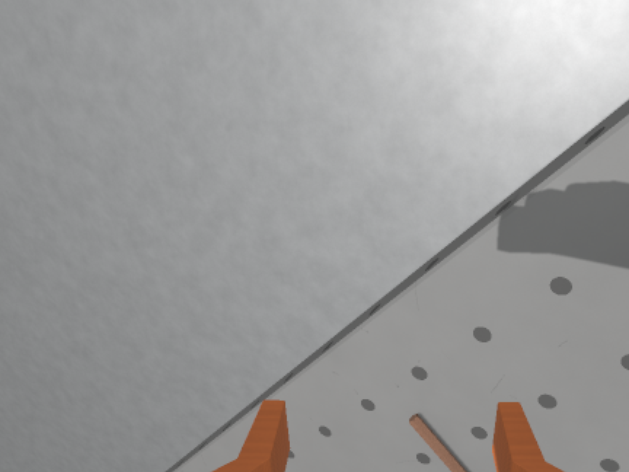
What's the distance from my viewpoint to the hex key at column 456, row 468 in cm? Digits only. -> 32
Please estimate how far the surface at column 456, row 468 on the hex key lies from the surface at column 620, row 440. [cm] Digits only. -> 9.9
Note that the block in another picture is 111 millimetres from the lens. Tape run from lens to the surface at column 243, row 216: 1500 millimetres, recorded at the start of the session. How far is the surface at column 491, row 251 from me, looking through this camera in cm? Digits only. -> 25.5
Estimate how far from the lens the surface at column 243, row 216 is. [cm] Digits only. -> 150
